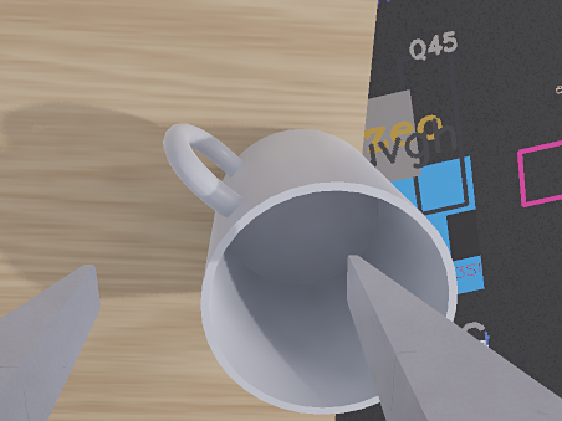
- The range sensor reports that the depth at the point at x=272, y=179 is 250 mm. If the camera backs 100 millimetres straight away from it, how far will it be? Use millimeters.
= 350
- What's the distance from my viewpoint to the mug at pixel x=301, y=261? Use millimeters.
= 381
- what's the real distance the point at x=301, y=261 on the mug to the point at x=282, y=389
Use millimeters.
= 128
